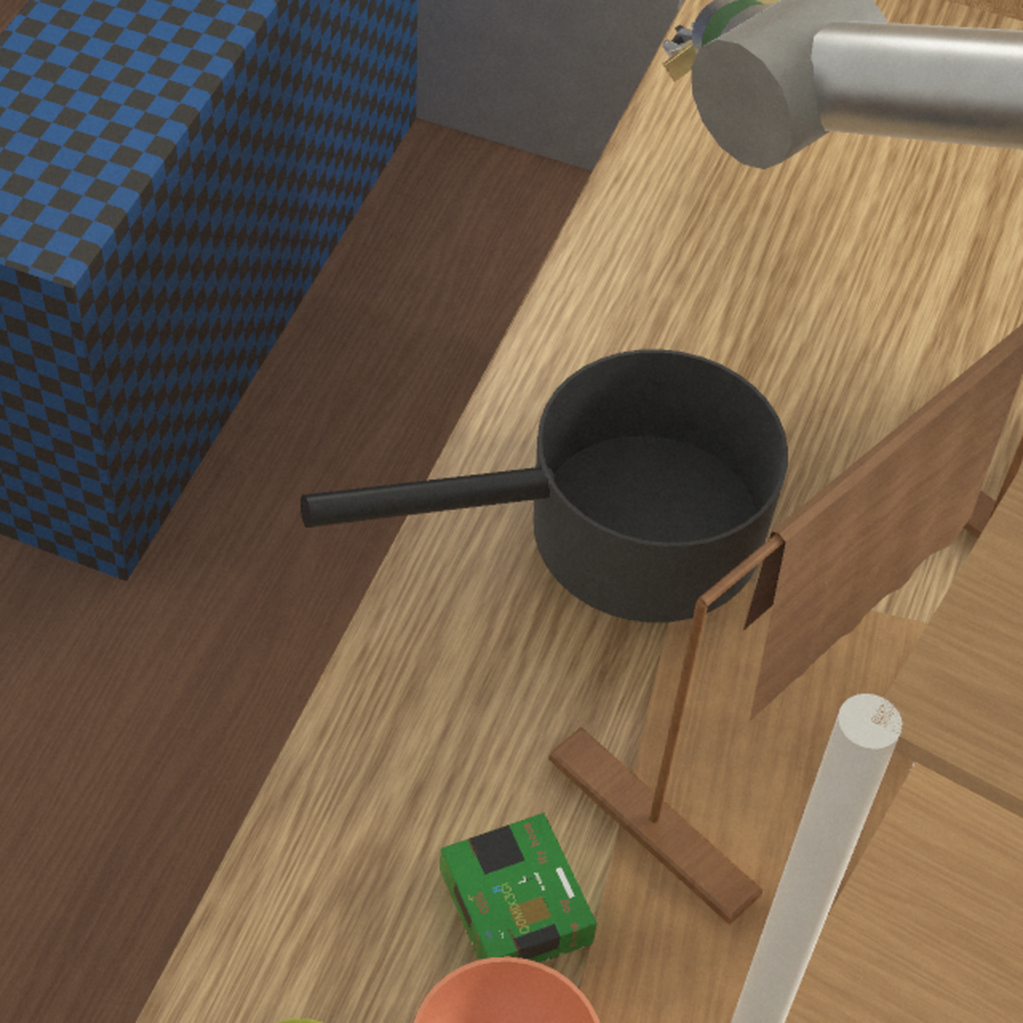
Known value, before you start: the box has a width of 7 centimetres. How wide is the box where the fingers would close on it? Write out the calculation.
Actual size ~ 7.0 cm (as stated)
There's nothing to calculate: the width is 7.0 cm.
